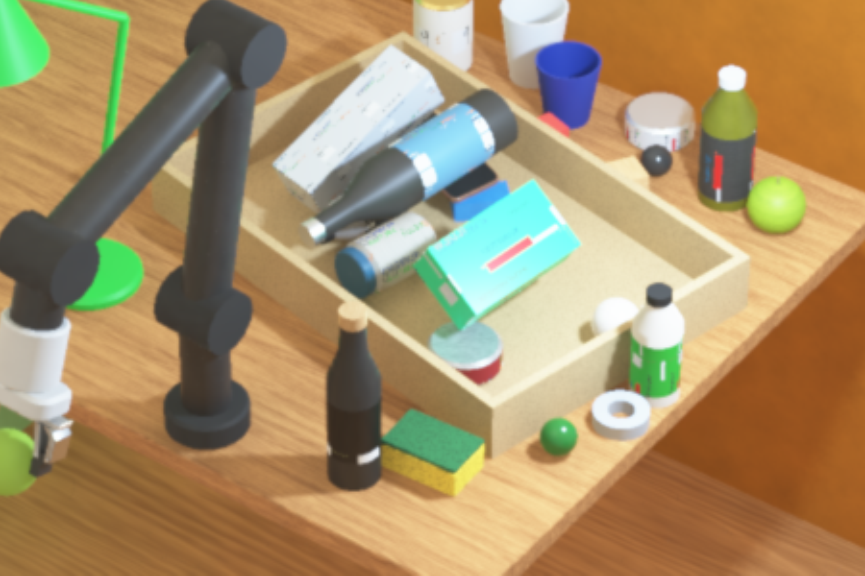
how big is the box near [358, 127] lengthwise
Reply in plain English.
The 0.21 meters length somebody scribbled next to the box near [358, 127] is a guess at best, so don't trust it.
Approximately 0.22 meters.
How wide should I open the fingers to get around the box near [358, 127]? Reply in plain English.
Probably around 0.08 meters.
